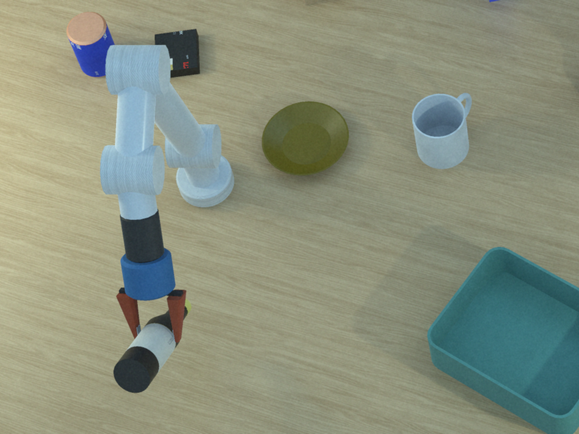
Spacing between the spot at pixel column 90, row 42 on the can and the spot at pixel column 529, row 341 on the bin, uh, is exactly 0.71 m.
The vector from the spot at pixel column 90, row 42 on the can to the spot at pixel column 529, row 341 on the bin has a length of 0.71 m.
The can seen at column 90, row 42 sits 2.46 m from the camera.
